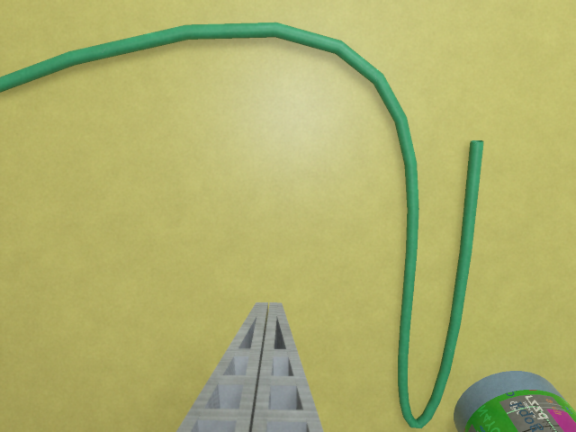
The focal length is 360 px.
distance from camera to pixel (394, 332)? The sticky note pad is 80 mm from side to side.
Looks like 217 mm.
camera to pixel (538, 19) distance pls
It's about 160 mm away.
